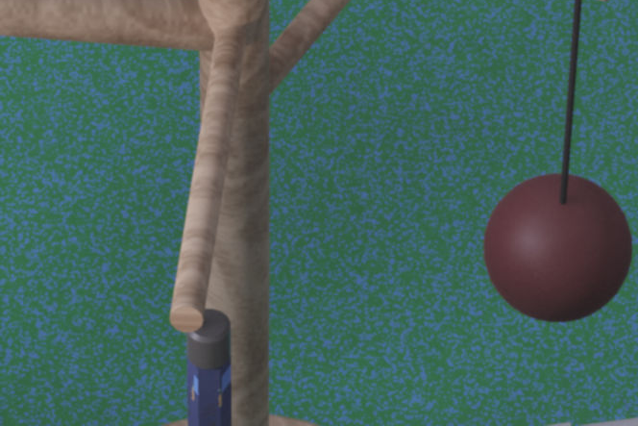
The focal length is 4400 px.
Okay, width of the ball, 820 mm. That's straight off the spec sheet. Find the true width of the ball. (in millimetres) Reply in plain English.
Roughly 39 mm. The 820 mm figure must have the wrong number or unit.
